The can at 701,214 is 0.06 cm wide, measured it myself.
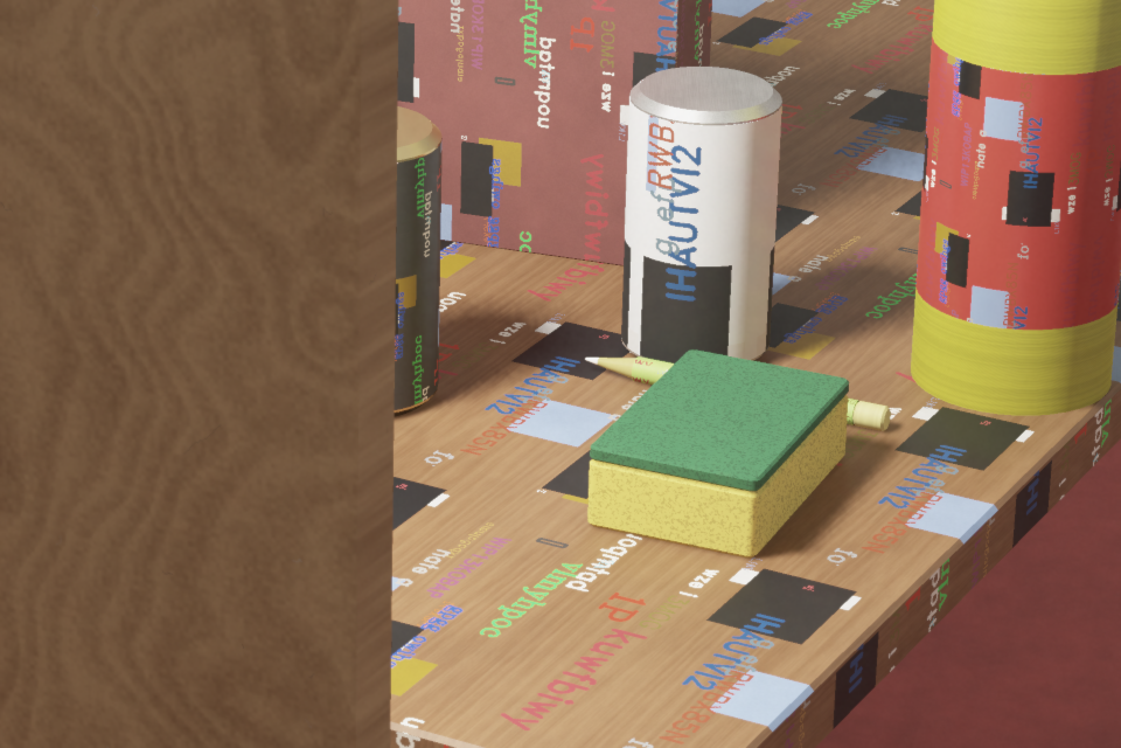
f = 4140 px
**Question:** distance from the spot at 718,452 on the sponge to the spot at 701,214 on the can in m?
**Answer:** About 0.16 m

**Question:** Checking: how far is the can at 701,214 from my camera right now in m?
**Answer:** About 1.78 m

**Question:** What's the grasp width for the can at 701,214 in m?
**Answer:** I think there's been a mix-up: it looks like 0.06 m, not 0.06 cm.

